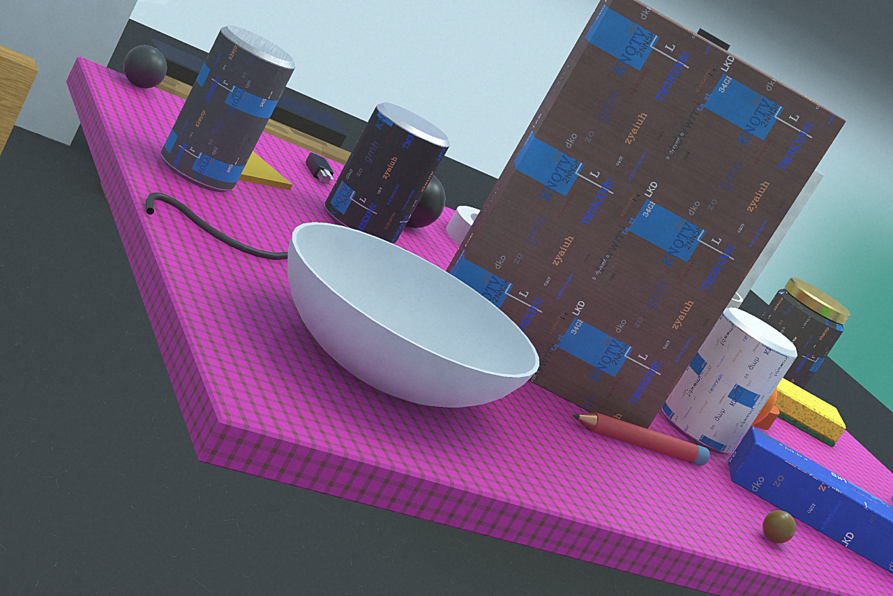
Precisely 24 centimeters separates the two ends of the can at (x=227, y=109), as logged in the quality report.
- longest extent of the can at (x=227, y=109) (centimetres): 24
